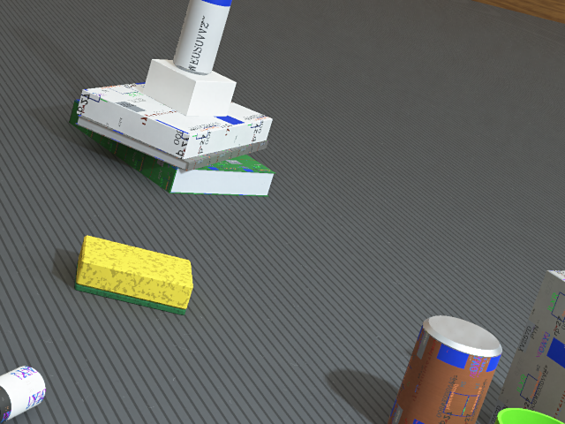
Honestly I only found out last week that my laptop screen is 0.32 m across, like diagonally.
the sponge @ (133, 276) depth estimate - 1.32 m
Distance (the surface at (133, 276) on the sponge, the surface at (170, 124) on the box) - 0.42 m
